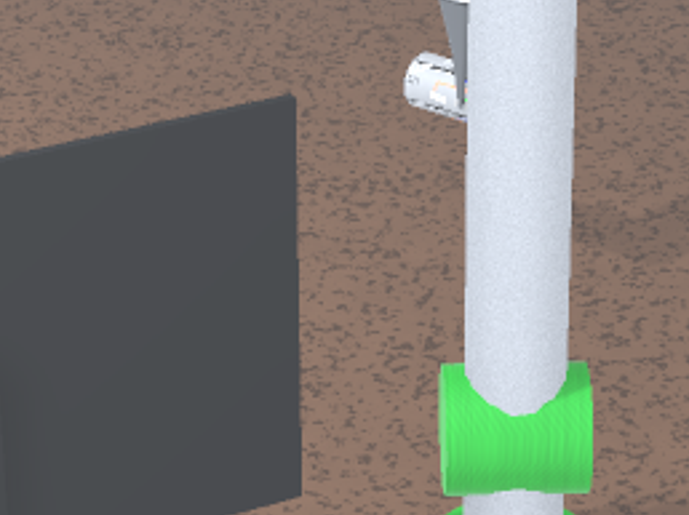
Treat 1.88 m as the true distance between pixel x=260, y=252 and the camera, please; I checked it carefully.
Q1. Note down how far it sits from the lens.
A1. Depth: 1.88 m.

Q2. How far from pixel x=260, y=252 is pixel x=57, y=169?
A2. It comes to 0.15 m.

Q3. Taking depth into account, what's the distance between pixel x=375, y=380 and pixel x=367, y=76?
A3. Straight line: 0.53 m.

